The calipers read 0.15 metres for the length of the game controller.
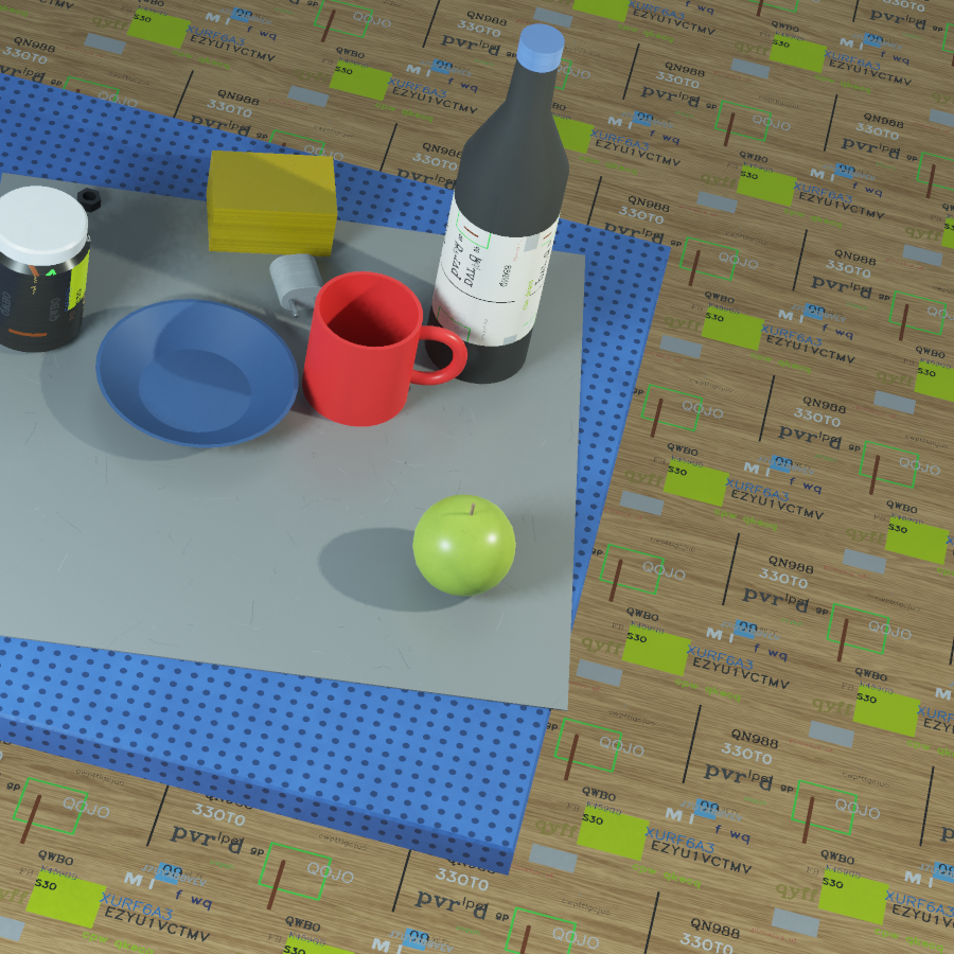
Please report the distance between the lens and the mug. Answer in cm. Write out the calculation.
True size ≈ 10.7 cm
Opposite edges: (315, 409), (418, 301)
Apparent size = sqrt((418 - 315)^2 + (409 - 301)^2) = 149 px
Focal length ≈ 3750 px
Depth = focal length * true size / apparent size = 3750 * 10.7 / 149 = 269.3 cm
